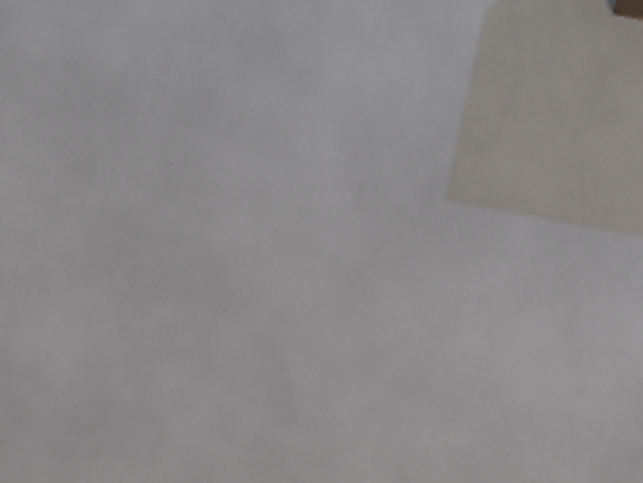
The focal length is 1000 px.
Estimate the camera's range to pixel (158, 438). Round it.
48 centimeters
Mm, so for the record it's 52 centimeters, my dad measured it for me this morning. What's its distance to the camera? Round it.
52 centimeters
